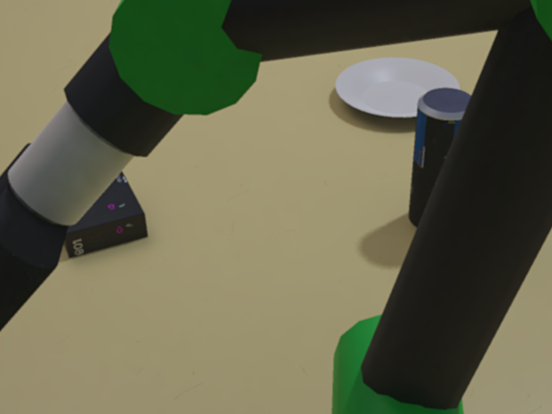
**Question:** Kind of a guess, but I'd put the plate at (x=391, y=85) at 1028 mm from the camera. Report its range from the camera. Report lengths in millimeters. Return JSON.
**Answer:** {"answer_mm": 1062}

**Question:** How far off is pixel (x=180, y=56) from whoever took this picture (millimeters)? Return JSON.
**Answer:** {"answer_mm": 394}

